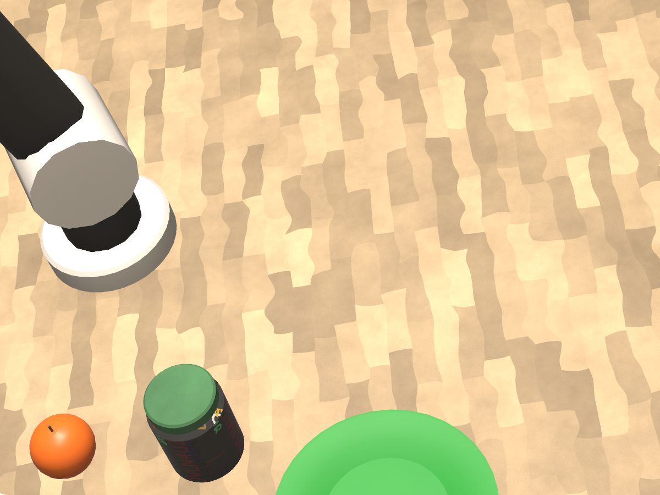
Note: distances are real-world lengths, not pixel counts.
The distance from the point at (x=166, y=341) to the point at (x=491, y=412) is 34.2 centimeters.
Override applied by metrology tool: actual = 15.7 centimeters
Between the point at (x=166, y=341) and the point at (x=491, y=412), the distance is 15.7 centimeters.
